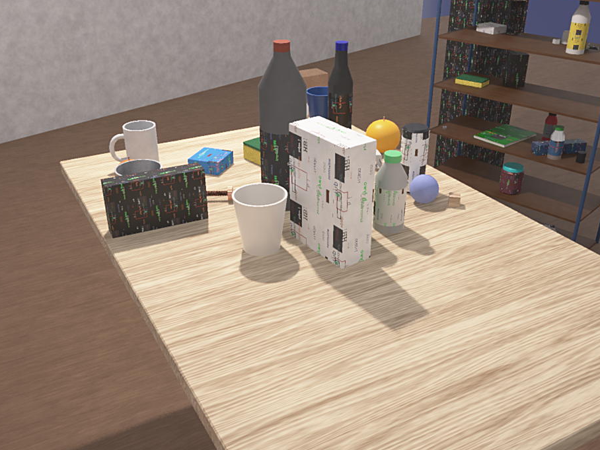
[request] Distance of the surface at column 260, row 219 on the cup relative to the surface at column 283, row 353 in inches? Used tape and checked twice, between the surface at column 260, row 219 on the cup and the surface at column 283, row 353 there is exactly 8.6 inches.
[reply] 8.6 inches.
